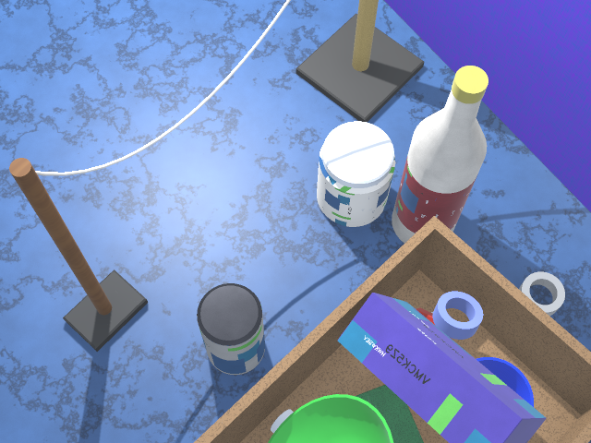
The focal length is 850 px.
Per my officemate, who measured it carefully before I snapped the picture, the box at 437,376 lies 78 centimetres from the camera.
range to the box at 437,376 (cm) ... 78
